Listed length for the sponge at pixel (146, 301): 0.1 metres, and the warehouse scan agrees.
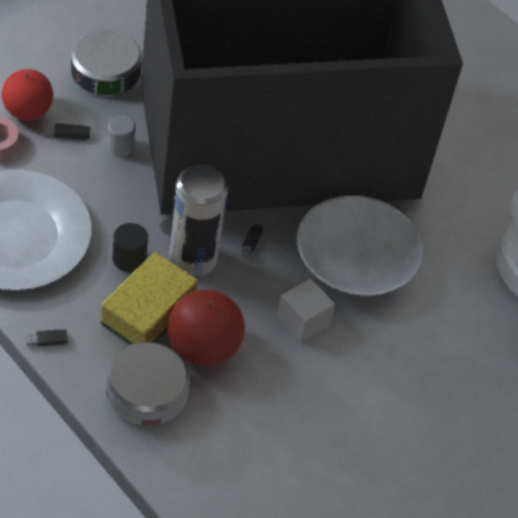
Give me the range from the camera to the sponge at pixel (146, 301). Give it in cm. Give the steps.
True size ≈ 10.0 cm (given)
Edge pixels: (119, 336), (173, 264)
Apparent size = √((173 - 119)² + (336 - 264)²) = 90 px
Focal length ≈ 1540 px
Depth = focal length · true size / apparent size = 1540 · 10.0 / 90 = 171.1 cm
